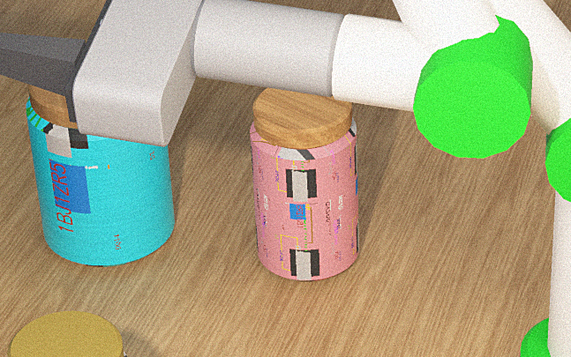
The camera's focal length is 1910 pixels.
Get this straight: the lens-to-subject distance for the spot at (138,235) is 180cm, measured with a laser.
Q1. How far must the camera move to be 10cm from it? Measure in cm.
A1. 170

